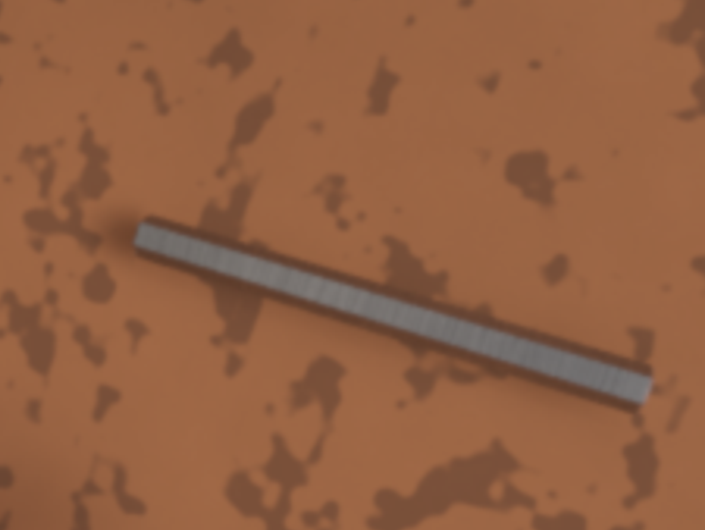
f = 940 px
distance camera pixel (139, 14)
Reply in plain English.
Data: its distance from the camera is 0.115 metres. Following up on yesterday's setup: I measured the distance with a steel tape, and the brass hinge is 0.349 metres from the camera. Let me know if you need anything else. Depth: 0.115 metres.
